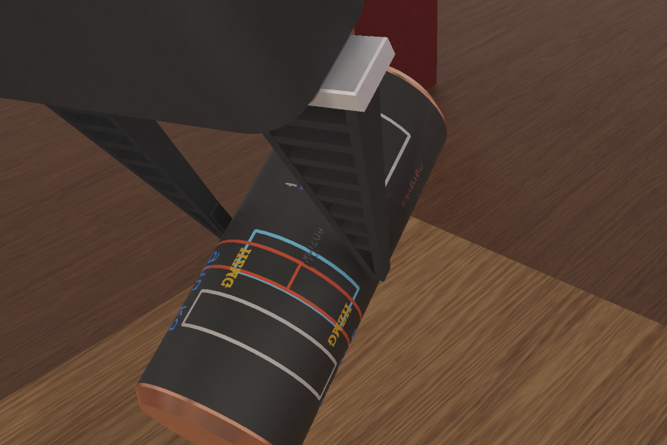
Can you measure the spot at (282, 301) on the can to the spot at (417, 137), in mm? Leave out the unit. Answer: 75
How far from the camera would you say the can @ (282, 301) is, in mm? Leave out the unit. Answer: 246
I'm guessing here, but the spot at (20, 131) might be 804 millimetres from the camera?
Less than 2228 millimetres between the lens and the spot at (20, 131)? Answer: no
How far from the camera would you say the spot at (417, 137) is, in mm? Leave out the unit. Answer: 279
